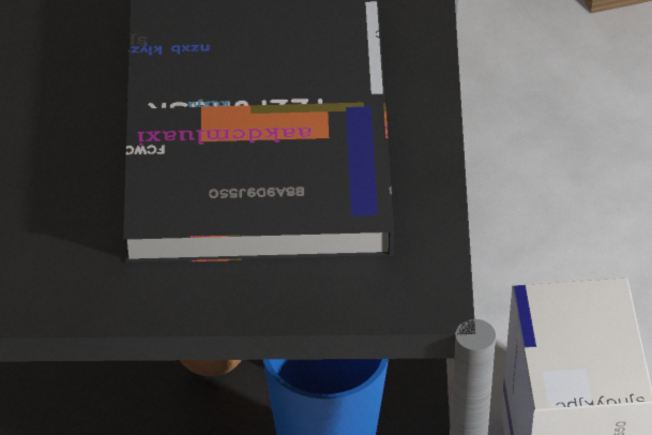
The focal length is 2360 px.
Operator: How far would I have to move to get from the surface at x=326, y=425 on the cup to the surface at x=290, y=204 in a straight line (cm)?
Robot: It comes to 14.6 centimeters.
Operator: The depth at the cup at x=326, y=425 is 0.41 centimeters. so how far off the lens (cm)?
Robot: That 0.41 centimeters doesn't fit this picture. I'd estimate 121.7 centimeters.
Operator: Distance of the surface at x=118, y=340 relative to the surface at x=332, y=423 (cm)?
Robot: They're about 16.2 centimeters apart.
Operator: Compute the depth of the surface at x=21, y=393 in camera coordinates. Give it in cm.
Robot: Looks like 134.2 centimeters.
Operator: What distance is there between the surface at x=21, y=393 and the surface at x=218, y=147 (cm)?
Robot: roughly 26.2 centimeters
